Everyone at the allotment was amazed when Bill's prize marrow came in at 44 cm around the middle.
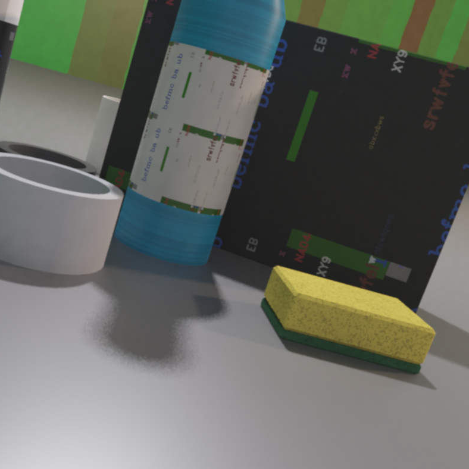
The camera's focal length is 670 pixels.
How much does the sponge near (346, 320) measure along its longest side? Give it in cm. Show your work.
Depth ≈ 41.4 cm
Edge pixels: (264, 298), (431, 343)
Apparent span = √((431 − 264)² + (343 − 298)²) = 173 px
Real span = depth × apparent span ÷ focal length = 41.4 × 173 ÷ 670 = 10.7 cm
